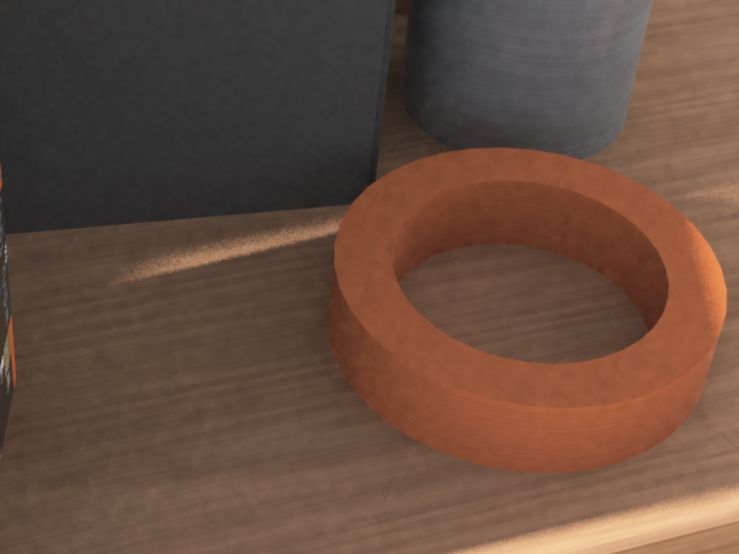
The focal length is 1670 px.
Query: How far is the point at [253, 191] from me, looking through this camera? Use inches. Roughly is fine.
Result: Around 19in
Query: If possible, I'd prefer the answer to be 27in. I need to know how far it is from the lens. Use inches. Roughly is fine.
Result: Around 19in
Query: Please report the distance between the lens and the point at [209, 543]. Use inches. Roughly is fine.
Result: Around 16in
